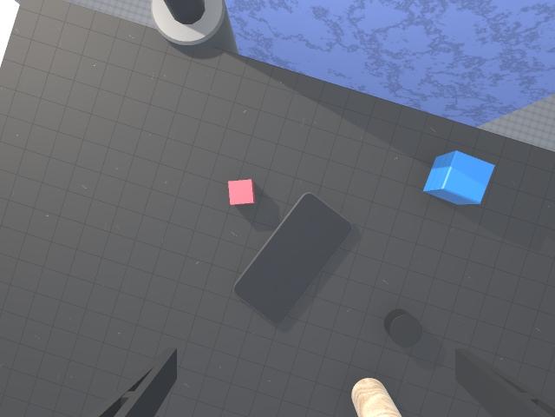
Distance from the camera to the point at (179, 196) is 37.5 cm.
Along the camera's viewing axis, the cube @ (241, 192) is 34.7 cm out.
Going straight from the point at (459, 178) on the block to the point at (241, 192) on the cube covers 24.2 cm.
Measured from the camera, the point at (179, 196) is 37.5 cm away.
